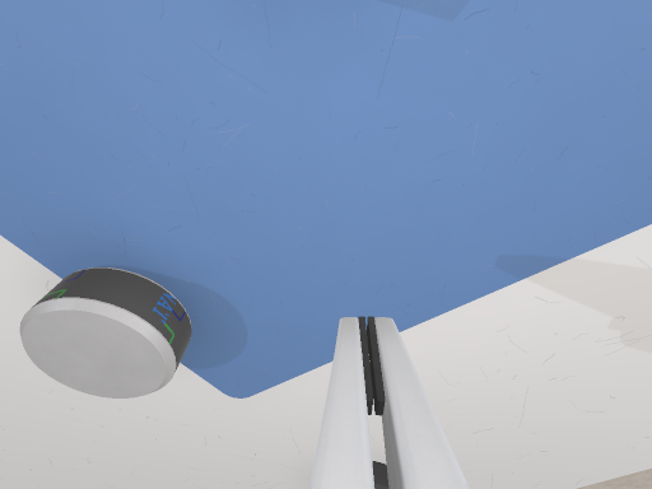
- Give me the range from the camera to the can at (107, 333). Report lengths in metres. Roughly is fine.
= 0.17
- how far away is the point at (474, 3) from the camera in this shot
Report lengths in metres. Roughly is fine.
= 0.12
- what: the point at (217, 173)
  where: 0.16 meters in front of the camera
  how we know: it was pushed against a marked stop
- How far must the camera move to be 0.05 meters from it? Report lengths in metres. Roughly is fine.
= 0.11
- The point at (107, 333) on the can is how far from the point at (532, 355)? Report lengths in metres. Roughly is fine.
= 0.28
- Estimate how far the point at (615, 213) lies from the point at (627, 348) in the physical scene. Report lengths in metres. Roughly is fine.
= 0.12
